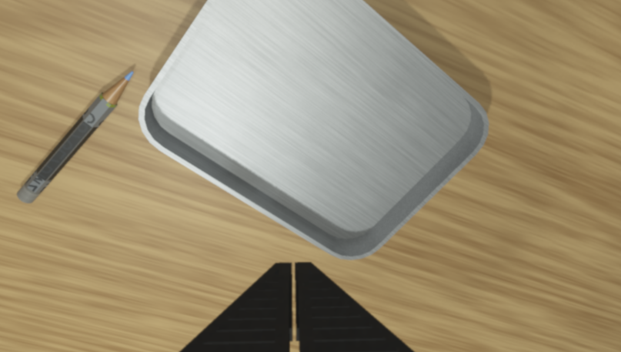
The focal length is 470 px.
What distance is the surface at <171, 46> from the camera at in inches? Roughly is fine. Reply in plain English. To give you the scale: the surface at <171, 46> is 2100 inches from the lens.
That 2100 inches doesn't fit this picture. I'd estimate 9 inches.
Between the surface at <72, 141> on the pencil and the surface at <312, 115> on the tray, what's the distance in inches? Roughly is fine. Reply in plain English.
Around 5 inches, point to point.
